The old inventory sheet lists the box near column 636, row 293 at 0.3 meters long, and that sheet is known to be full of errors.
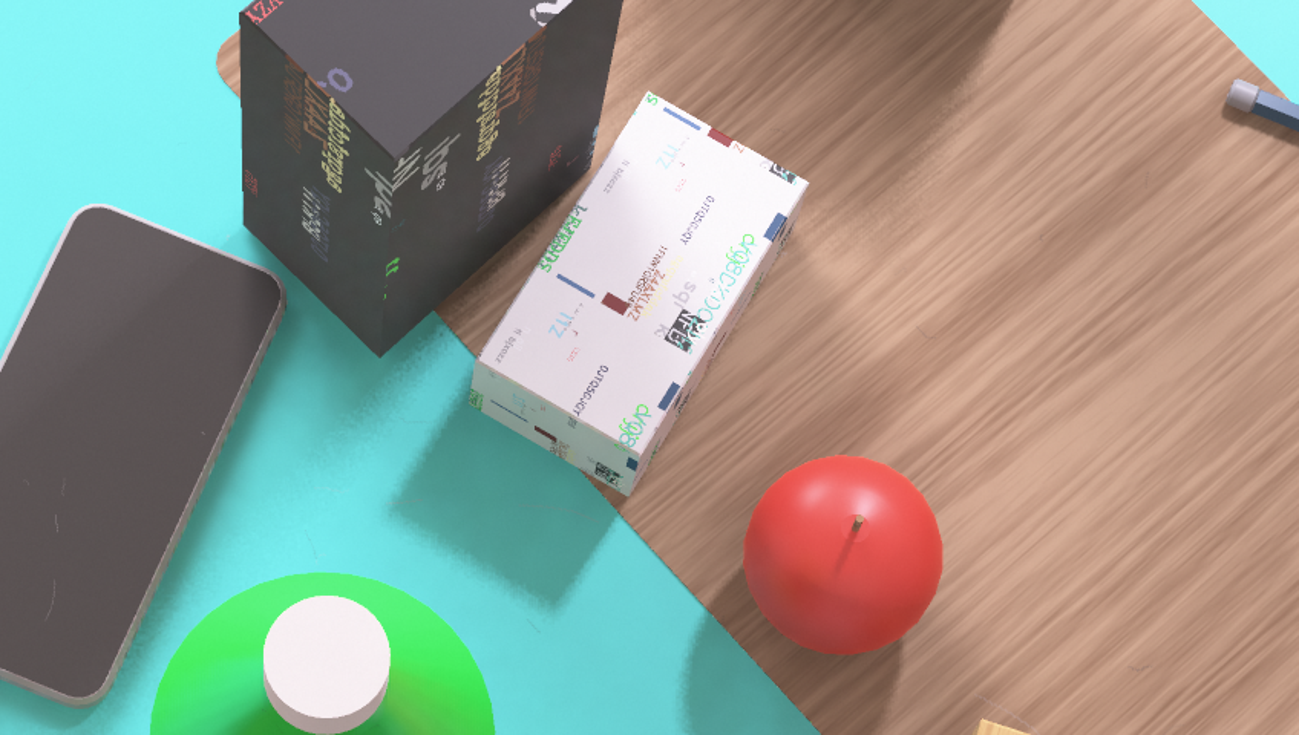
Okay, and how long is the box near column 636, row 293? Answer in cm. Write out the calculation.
Distance ≈ 129.7 cm
Edge pixels: (541, 446), (730, 139)
Span in pixels = √((730 − 541)² + (446 − 139)²) = 361 px
Focal length ≈ 4040 px
Actual span = distance × span in pixels / focal length = 129.7 × 361 / 4040 = 11.6 cm
